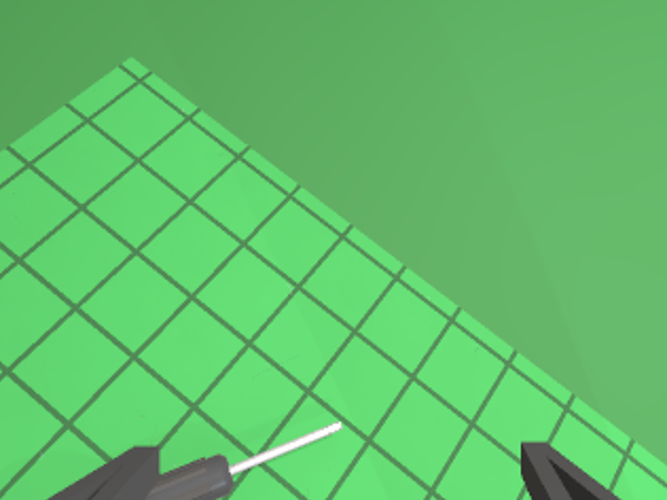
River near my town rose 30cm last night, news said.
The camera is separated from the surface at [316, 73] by 42cm.
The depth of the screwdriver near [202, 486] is 30cm.
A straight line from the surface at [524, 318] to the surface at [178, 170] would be 24cm long.
